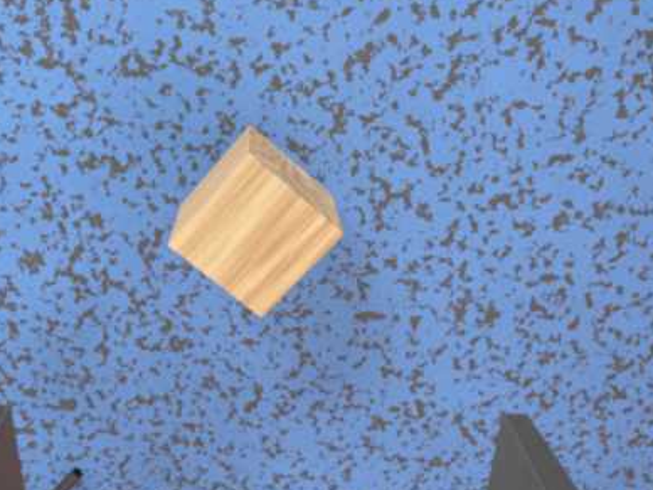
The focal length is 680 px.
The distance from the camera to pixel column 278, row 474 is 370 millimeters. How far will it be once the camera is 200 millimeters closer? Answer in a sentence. That comes to 170 millimeters.
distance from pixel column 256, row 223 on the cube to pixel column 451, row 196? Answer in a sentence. The Euclidean distance from pixel column 256, row 223 on the cube to pixel column 451, row 196 measures 101 millimeters.
